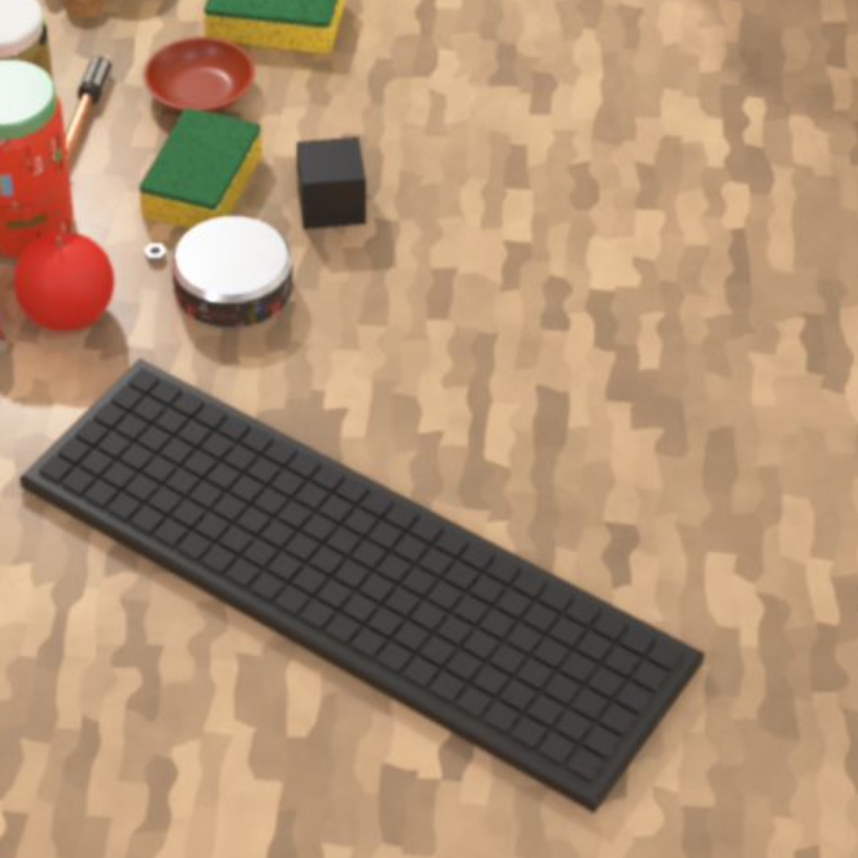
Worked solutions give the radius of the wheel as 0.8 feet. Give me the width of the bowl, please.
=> I'd put it at 0.3 feet.
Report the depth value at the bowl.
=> The bowl sits about 6.3 feet away.
